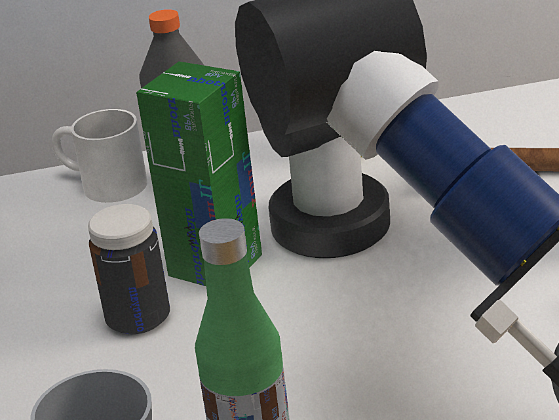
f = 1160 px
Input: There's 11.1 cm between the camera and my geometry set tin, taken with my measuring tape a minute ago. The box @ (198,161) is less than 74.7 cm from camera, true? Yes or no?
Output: no
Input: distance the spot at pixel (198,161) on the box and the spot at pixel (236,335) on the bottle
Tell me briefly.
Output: Estimated: 28.6 cm.
